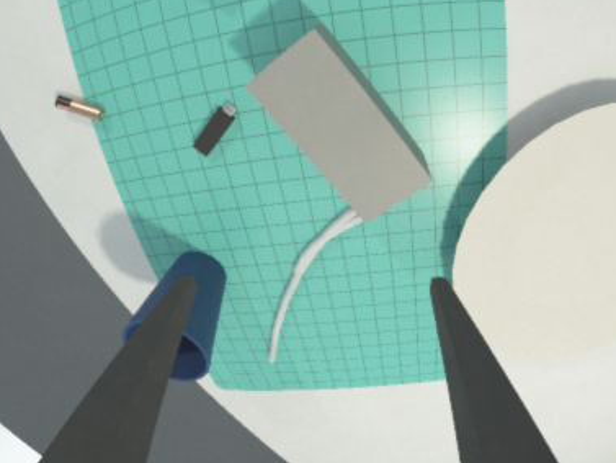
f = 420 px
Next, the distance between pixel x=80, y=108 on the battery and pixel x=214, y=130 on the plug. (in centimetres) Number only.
11.1

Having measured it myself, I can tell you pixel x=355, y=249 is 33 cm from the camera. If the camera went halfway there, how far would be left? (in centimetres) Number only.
16.5

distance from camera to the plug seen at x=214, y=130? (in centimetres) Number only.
28

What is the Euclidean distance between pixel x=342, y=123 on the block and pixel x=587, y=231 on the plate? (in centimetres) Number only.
23

